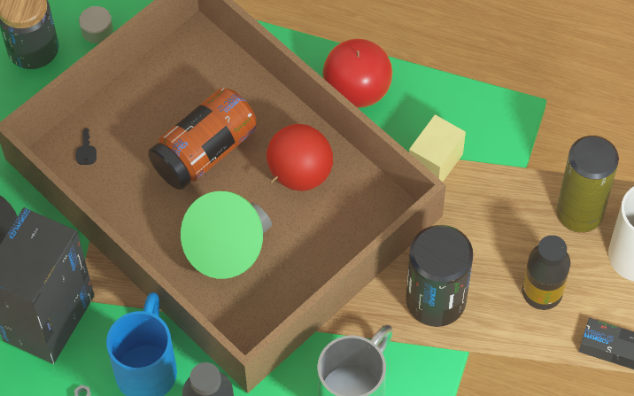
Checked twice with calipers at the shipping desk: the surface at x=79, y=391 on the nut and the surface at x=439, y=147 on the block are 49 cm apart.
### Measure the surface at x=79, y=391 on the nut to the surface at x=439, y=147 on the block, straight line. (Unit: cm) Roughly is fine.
49 cm.

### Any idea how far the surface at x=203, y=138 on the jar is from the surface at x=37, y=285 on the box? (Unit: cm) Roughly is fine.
30 cm.

